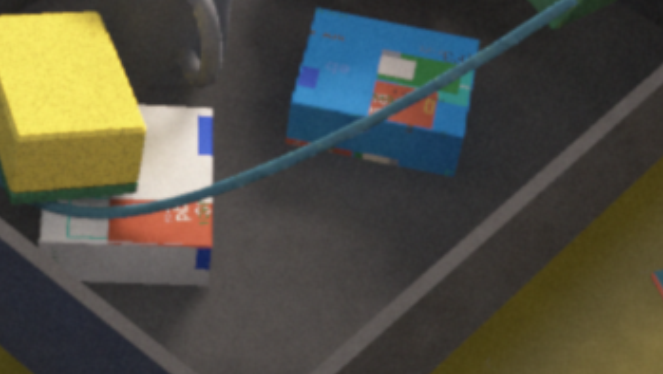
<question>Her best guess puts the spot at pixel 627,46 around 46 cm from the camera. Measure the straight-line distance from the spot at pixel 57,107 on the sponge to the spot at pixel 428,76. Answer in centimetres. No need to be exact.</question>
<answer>20</answer>
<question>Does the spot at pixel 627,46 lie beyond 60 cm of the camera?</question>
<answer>Yes</answer>
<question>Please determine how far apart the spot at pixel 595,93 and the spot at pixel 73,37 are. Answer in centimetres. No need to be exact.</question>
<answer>28</answer>
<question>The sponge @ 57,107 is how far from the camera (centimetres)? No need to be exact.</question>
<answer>75</answer>
